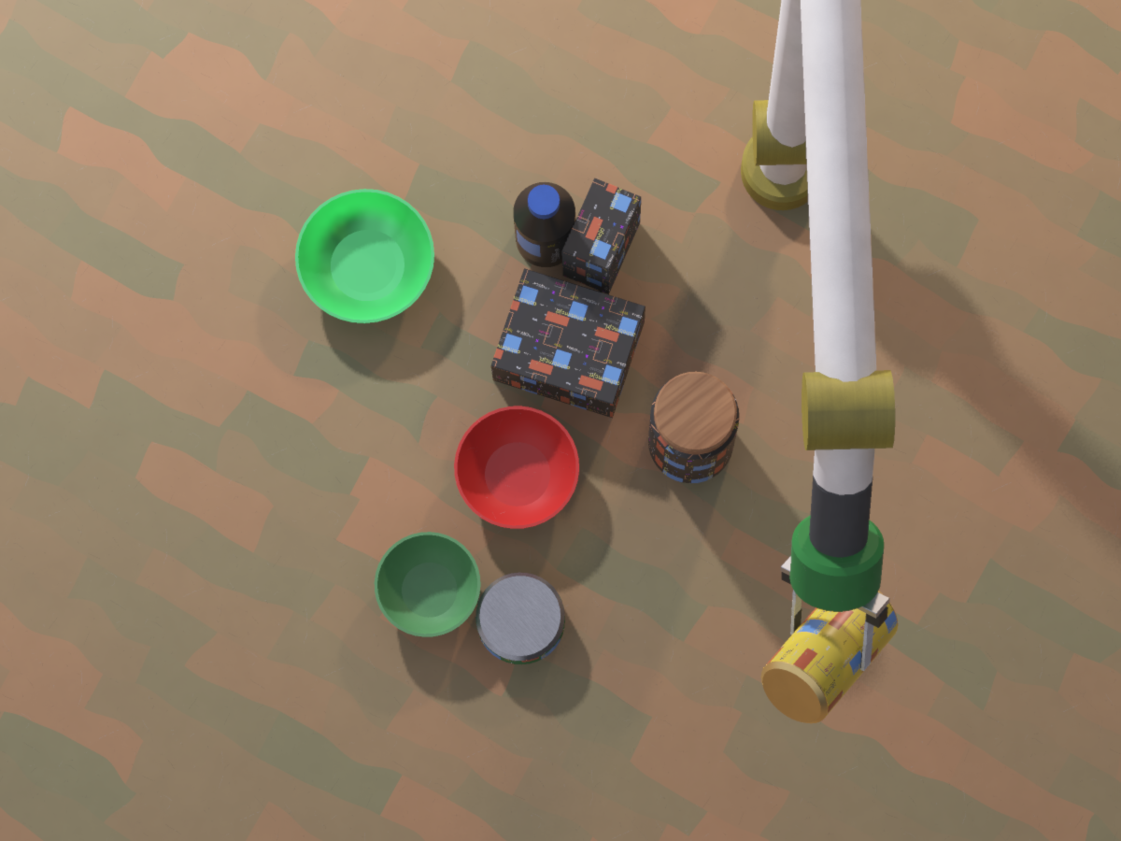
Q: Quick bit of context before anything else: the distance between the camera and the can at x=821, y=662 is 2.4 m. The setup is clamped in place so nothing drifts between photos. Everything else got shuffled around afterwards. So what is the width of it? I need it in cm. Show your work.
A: Distance from the camera ≈ 240.0 cm (your figure)
Endpoints: (791, 636), (850, 686)
Span in the image = √((850 − 791)² + (686 − 636)²) = 77 px
Focal length ≈ 2840 px
Actual span = distance from the camera × span in the image / focal length = 240.0 × 77 / 2840 = 6.5 cm
